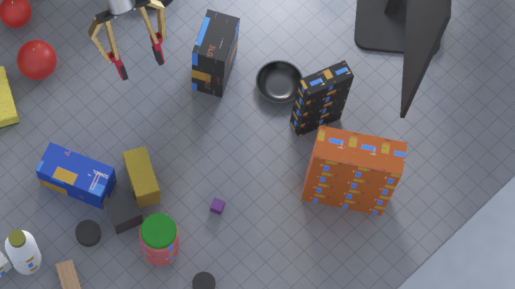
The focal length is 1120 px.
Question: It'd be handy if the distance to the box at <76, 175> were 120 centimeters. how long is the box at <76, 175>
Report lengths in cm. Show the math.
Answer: Depth ≈ 207.9 cm
Opposite edges: (41, 161), (111, 190)
Size in the image = √((111 − 41)² + (190 − 161)²) = 76 px
Physical size = depth × size in the image ÷ focal length = 207.9 × 76 ÷ 1120 = 14.1 cm
